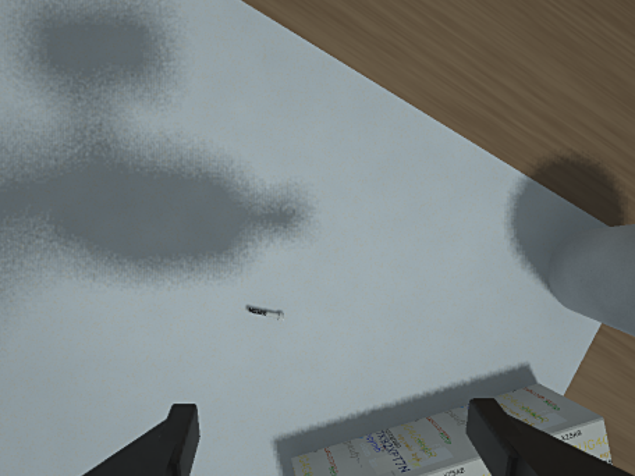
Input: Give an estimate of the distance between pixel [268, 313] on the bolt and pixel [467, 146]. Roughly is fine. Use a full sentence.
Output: The straight-line distance between pixel [268, 313] on the bolt and pixel [467, 146] is 15 cm.
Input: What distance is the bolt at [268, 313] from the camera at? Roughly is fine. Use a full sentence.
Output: The distance between the lens and the bolt at [268, 313] is 21 cm.
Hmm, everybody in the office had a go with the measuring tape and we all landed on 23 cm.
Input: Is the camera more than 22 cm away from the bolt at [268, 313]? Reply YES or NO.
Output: YES
